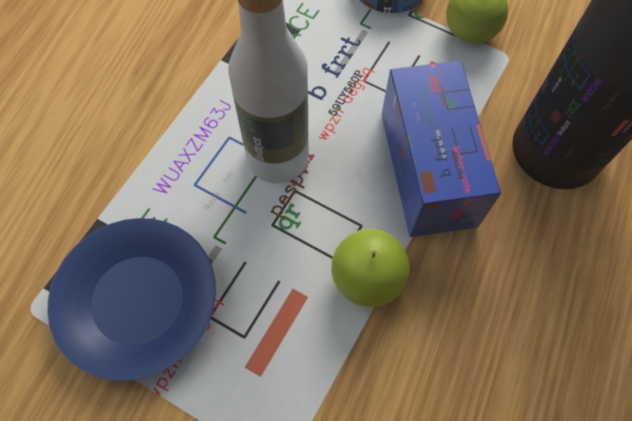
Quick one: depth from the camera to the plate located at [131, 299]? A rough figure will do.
Approx. 53 cm
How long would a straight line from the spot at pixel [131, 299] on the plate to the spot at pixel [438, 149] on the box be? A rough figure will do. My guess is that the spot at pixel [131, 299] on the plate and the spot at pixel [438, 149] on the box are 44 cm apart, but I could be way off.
Approx. 29 cm
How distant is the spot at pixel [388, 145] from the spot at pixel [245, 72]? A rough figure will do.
Approx. 20 cm
